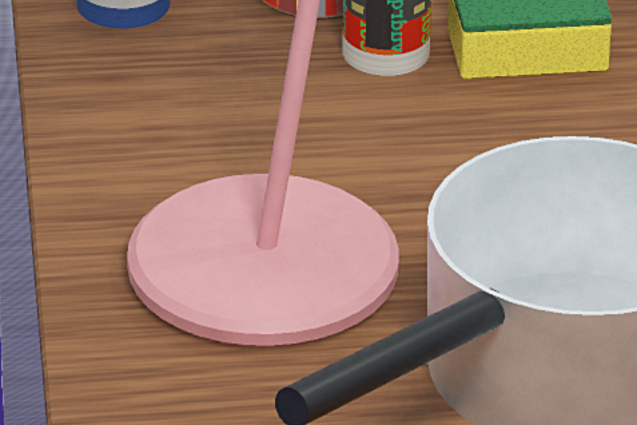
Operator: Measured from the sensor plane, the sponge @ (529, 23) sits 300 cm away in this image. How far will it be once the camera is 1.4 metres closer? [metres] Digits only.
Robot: 1.6
